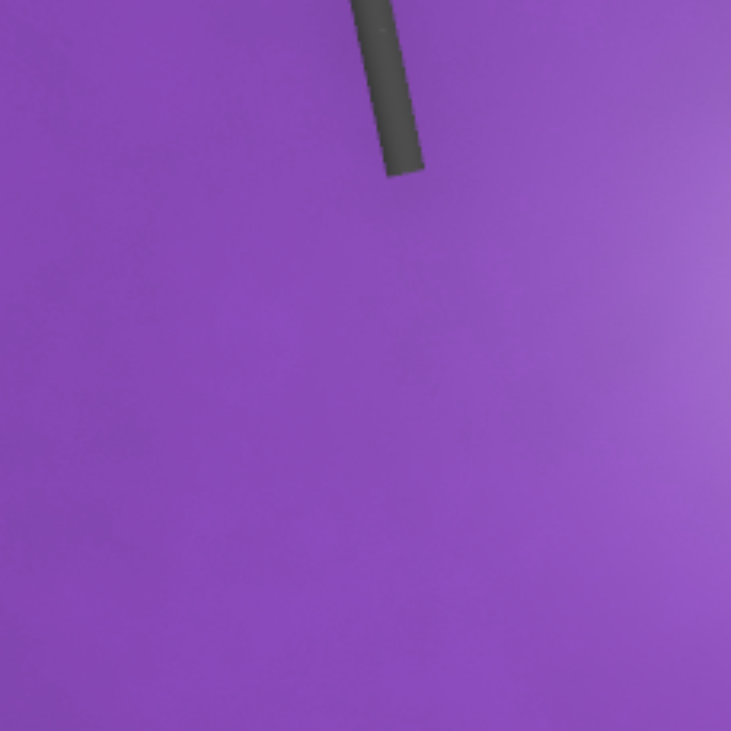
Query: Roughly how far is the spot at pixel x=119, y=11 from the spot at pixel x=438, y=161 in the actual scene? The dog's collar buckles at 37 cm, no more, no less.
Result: 5.9 cm
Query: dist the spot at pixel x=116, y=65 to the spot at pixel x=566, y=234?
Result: 8.2 cm
